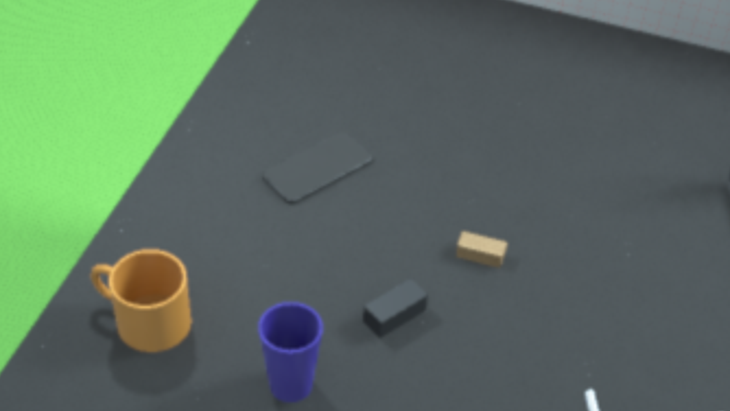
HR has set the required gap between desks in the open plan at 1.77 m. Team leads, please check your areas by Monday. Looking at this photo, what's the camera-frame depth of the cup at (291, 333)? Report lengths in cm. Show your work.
Physical size ≈ 11.2 cm
Edge pixels: (290, 302), (290, 401)
Size in the image = 401 - 302 = 99 px
Focal length ≈ 1200 px
Depth = focal length × physical size / size in the image = 1200 × 11.2 / 99 = 135.8 cm
